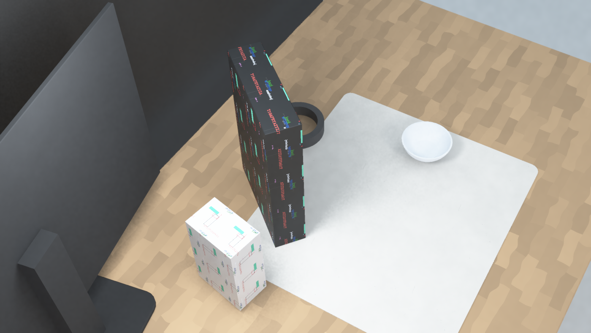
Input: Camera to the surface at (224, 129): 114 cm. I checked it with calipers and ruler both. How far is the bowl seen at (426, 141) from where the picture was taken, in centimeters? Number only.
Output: 110.7
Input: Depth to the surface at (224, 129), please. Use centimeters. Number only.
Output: 114
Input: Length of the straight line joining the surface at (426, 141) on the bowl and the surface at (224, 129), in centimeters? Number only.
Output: 31.4
